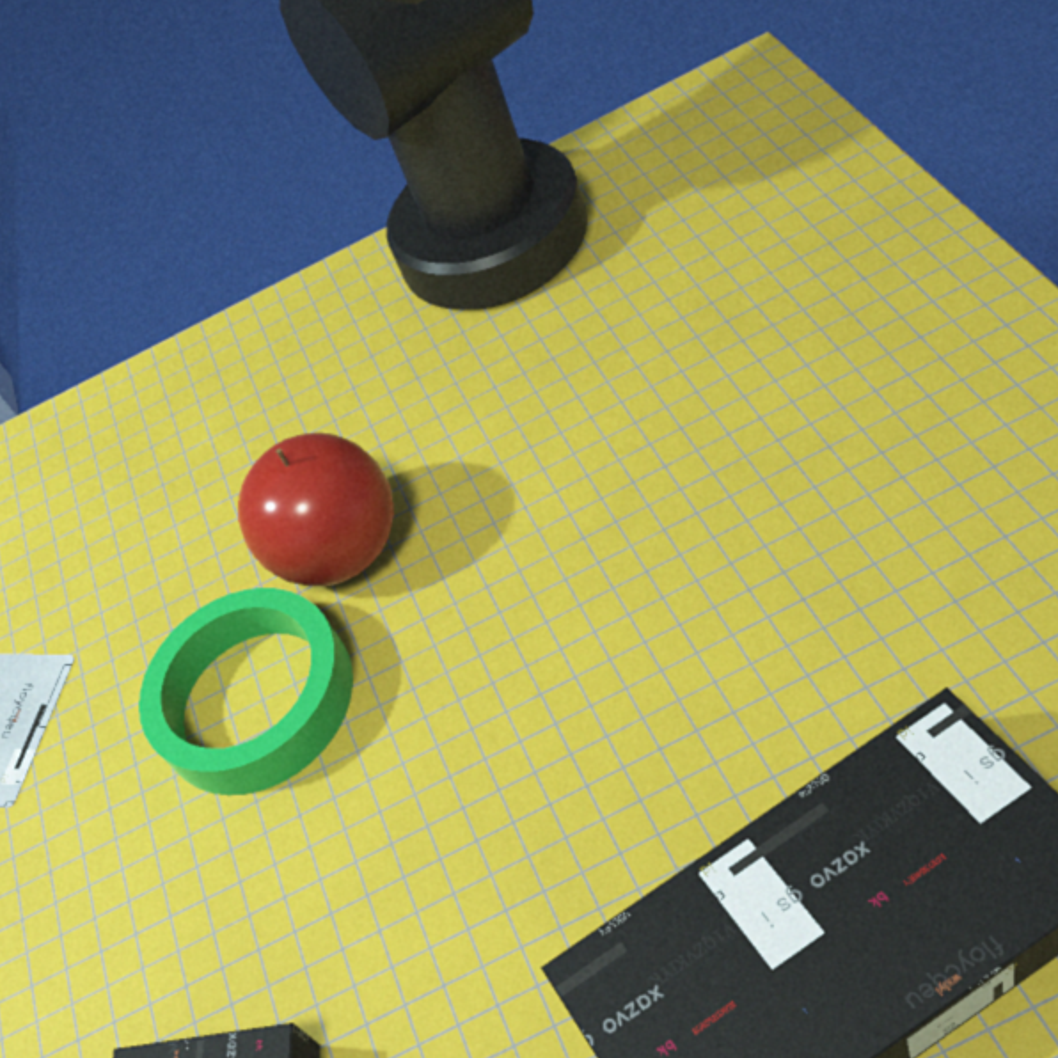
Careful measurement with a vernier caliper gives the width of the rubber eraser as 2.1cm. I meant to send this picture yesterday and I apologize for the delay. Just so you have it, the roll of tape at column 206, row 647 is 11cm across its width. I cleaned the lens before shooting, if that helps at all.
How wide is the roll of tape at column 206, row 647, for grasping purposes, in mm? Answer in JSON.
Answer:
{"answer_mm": 110}
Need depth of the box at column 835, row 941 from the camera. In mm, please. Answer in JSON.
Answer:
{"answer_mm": 535}
